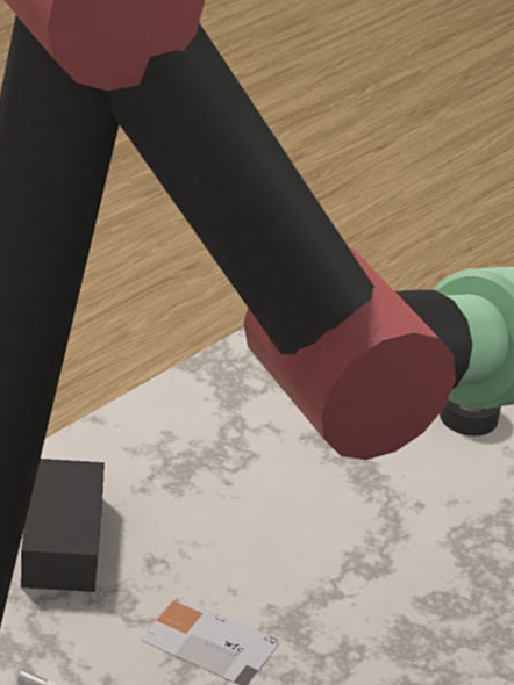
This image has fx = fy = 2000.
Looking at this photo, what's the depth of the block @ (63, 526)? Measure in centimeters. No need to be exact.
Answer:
147 cm
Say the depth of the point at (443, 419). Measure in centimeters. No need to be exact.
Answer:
167 cm
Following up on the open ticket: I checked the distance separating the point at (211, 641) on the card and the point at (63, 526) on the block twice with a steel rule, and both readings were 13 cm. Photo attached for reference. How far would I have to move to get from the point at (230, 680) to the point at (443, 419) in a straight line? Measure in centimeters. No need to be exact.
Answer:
33 cm
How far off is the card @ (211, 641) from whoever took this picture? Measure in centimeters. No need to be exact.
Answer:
135 cm
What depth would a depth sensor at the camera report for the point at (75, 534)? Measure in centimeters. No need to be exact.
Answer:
137 cm
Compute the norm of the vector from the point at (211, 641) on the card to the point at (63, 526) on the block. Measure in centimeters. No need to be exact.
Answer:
13 cm
